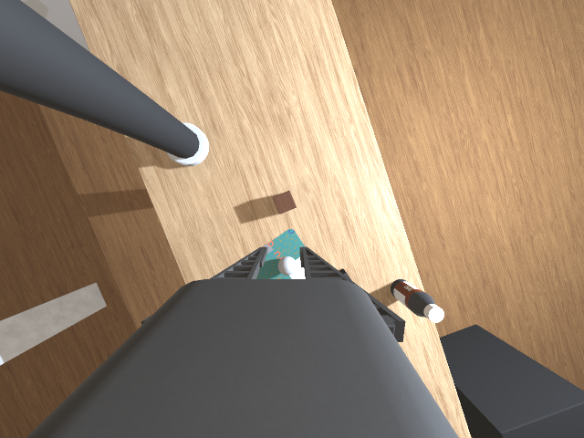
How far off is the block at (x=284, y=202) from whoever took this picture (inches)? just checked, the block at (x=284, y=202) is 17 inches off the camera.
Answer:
17 inches
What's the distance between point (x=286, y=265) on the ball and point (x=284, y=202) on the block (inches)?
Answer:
5 inches
